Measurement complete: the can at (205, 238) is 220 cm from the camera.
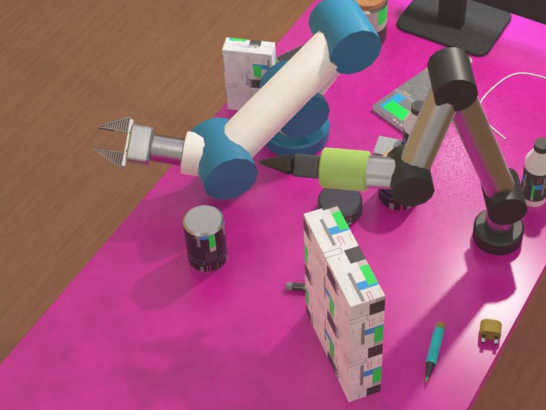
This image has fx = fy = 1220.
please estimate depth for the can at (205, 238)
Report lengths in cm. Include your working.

Distance from the camera = 220.0 cm (given)
No estimate is needed, so the answer is 220.0 cm.
